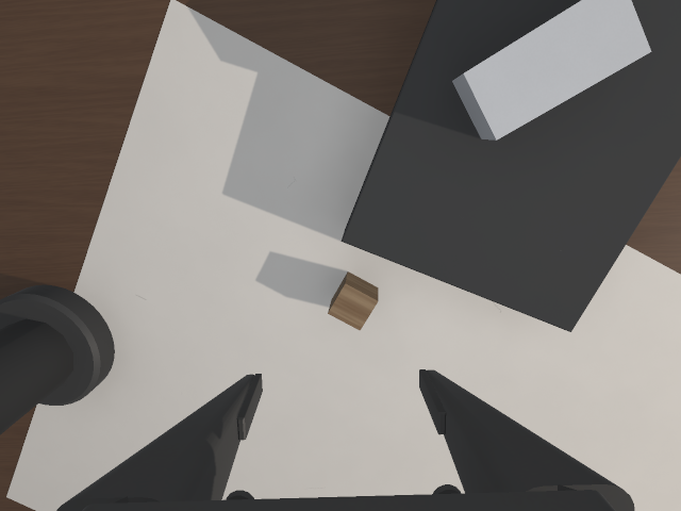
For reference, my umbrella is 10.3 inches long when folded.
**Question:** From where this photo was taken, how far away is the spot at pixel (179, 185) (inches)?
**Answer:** roughly 10.9 inches

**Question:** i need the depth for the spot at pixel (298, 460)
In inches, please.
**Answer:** roughly 13 inches

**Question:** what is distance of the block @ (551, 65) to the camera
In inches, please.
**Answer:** roughly 7.1 inches

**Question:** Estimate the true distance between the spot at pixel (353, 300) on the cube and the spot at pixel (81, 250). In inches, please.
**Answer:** roughly 7.7 inches

